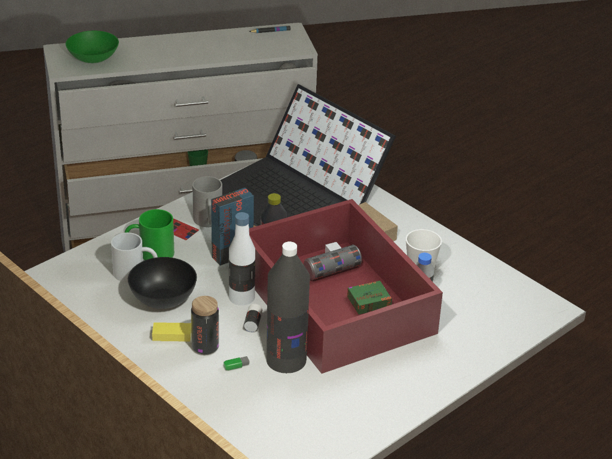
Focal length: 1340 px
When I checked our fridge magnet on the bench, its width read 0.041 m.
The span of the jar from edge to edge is 0.06 m.
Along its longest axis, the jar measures 0.13 m.
